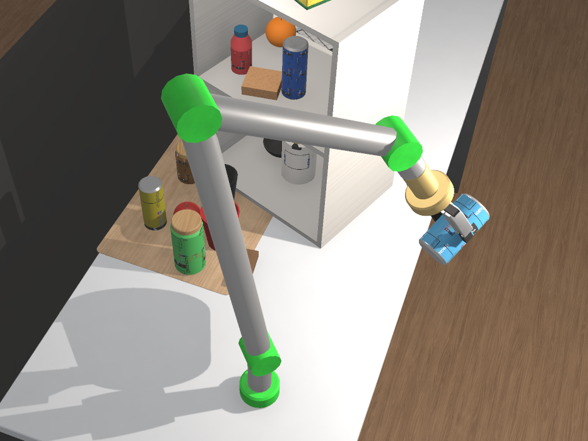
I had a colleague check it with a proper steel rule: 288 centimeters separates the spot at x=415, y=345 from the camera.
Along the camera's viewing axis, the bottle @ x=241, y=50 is 186 centimeters out.
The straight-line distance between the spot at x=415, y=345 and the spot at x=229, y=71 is 135 centimeters.
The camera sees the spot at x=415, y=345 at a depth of 288 centimeters.
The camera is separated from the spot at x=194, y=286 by 187 centimeters.
